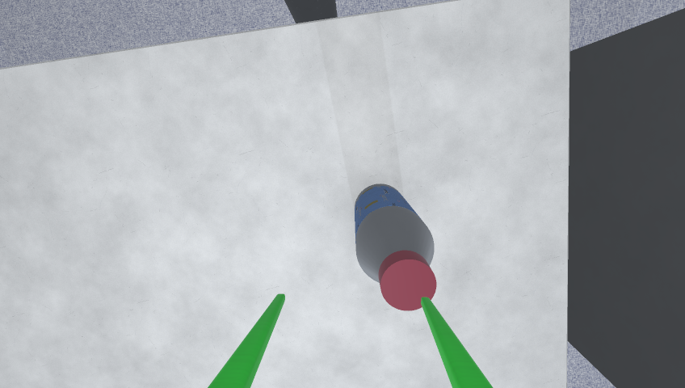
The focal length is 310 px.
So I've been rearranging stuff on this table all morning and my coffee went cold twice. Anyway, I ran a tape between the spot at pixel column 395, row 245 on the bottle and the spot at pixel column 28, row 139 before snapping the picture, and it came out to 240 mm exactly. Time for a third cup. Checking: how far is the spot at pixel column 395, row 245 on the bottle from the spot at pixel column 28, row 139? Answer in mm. 240
